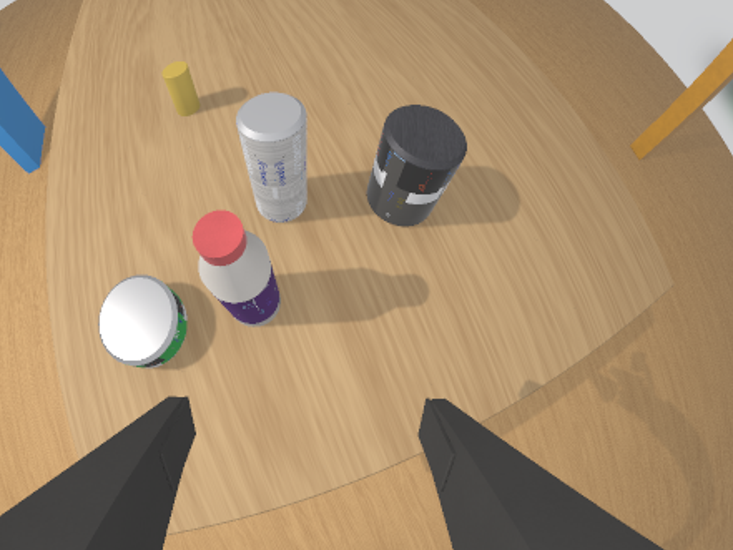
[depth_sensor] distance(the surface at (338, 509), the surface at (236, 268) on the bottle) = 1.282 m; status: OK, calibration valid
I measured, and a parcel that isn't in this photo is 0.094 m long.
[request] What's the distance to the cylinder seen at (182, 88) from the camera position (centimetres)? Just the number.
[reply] 46.9
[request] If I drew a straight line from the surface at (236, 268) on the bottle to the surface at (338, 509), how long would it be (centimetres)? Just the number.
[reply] 128.2
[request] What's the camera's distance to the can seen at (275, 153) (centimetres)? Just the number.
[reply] 33.7
